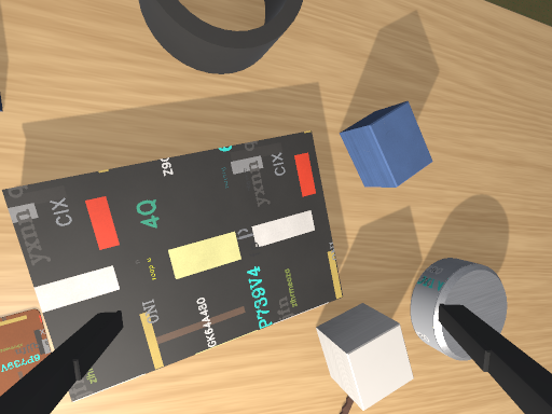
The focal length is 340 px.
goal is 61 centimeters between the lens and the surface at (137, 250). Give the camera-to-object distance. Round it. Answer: That's 20 centimeters.
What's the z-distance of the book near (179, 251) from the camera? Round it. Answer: Depth: 21 centimeters.
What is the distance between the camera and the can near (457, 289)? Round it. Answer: Its depth is about 28 centimeters.
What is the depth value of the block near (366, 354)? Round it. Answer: Roughly 24 centimeters.
